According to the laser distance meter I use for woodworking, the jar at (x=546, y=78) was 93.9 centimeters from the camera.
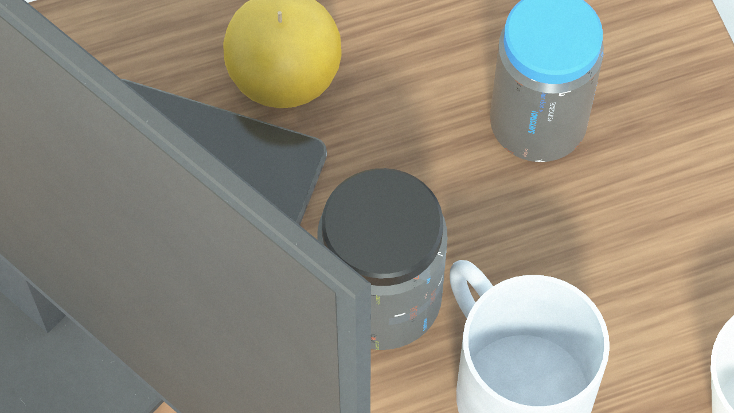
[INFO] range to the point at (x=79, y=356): 96.5 centimeters
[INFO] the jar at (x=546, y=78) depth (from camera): 93.9 centimeters
